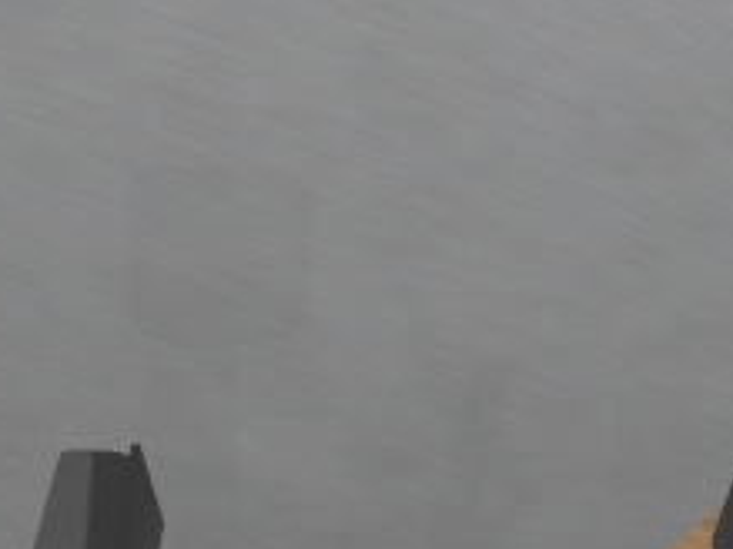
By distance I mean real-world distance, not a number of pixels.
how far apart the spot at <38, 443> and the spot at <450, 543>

Around 16.3 cm, point to point.

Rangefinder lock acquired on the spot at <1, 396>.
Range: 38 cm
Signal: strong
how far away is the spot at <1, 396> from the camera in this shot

Depth: 38 cm.

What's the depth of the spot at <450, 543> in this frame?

That's 43.1 cm.

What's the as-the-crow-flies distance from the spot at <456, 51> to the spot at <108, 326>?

It comes to 15 cm.

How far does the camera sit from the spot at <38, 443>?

The depth is 39.9 cm.

